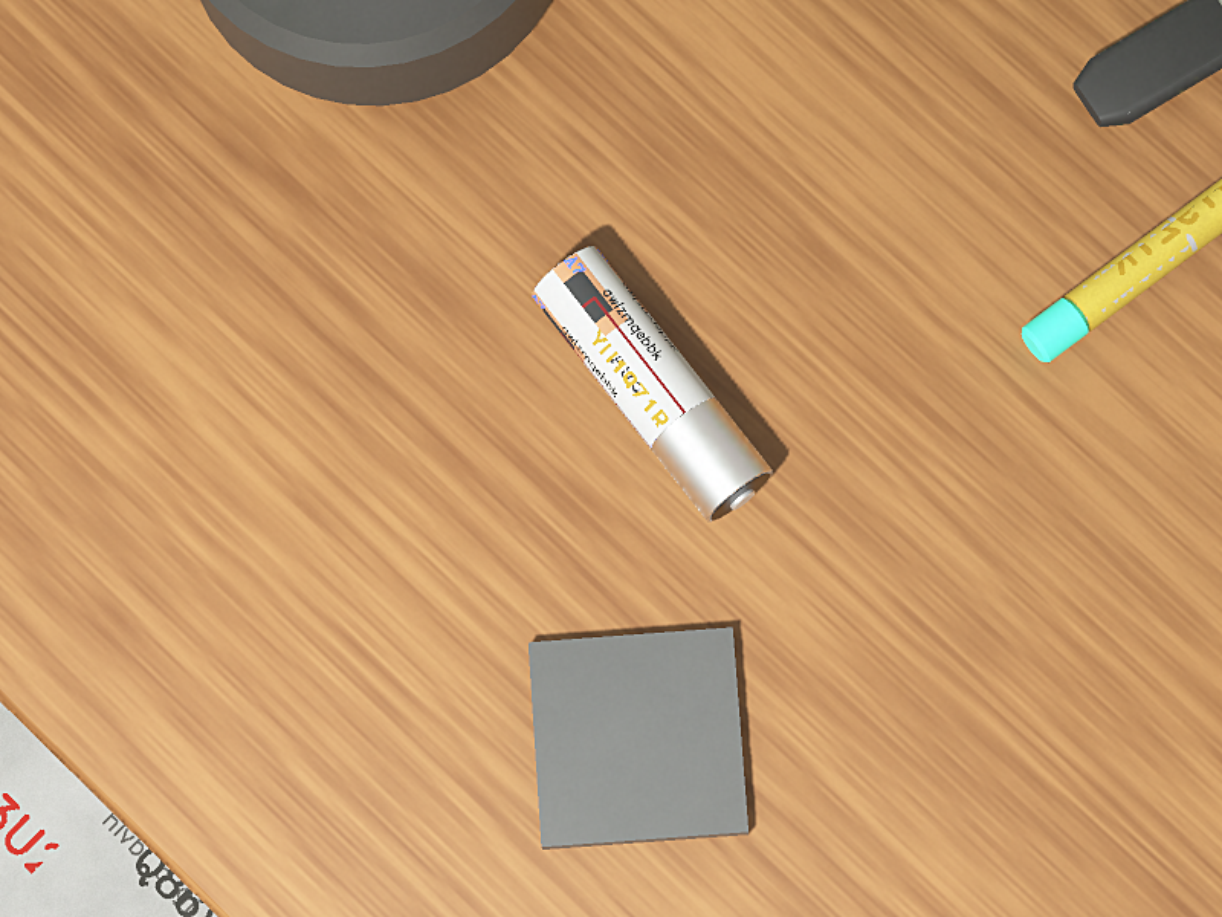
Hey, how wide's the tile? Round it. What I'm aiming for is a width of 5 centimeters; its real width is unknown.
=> About 4 centimeters across.
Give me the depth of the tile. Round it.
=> It's 78 centimeters away.
